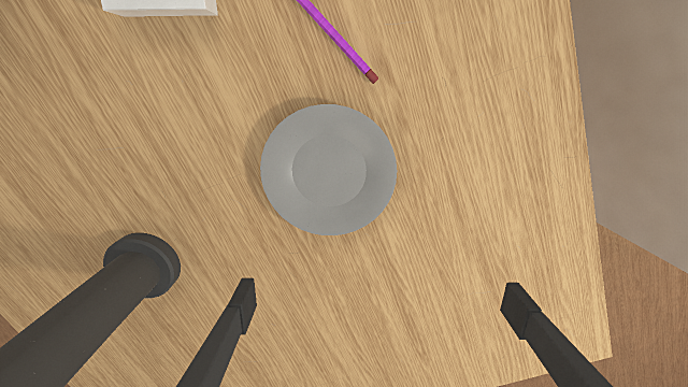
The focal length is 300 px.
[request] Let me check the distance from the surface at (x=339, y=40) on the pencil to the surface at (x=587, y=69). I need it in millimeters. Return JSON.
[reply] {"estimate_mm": 578}
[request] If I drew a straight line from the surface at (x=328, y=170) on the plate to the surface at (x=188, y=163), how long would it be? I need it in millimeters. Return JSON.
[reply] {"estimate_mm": 167}
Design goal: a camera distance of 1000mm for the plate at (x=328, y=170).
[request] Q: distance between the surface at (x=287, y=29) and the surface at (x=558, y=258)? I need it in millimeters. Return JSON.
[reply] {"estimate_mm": 437}
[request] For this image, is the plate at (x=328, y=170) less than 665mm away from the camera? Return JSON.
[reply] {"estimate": true}
